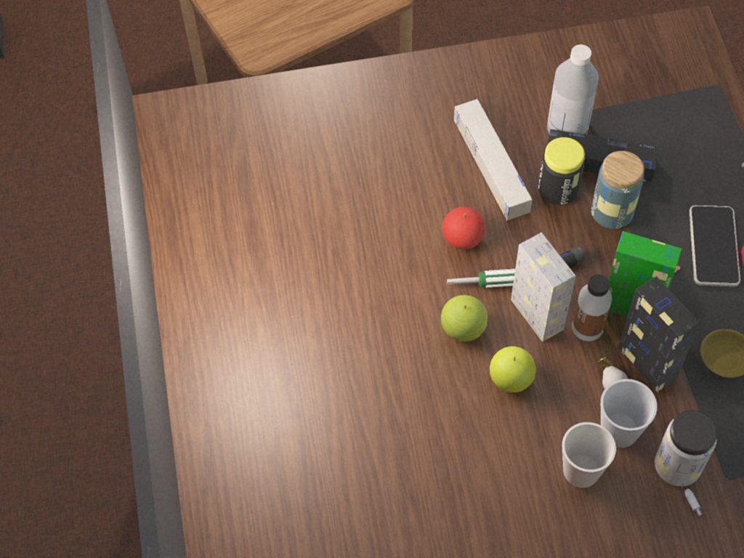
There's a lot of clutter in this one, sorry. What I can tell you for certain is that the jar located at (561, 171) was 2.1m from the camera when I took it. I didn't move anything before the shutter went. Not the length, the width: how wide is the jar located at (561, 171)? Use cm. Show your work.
Distance = 210.0 cm (given)
Endpoints: (541, 167), (581, 174)
Size in the image = √((581 − 541)² + (174 − 167)²) = 41 px
Focal length ≈ 1350 px
Actual size = distance × size in the image / focal length = 210.0 × 41 / 1350 = 6.4 cm
